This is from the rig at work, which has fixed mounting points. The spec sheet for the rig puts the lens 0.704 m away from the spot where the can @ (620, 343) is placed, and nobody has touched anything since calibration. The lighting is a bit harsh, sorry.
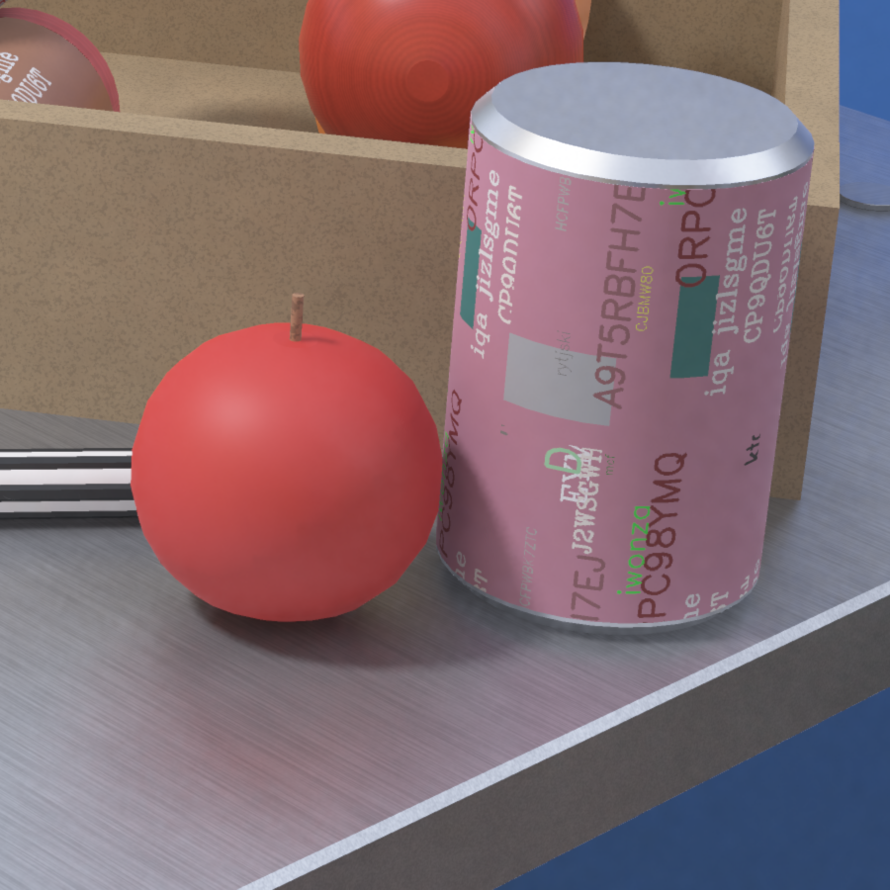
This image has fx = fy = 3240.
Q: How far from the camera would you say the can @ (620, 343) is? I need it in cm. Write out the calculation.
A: Distance = 70.4 cm (your figure)
Answer: 70.4 cm
